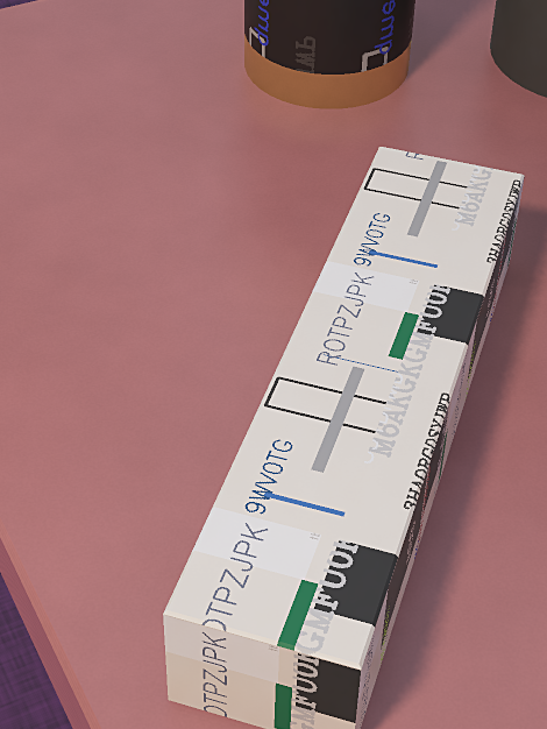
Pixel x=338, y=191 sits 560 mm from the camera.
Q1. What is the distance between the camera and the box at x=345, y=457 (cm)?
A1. 40.4

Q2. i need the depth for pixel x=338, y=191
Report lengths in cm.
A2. 56

